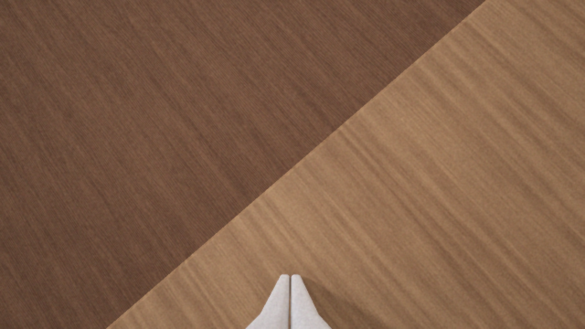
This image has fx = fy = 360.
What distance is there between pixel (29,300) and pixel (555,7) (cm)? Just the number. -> 109.6
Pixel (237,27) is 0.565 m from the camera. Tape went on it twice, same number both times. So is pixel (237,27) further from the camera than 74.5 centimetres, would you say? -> No
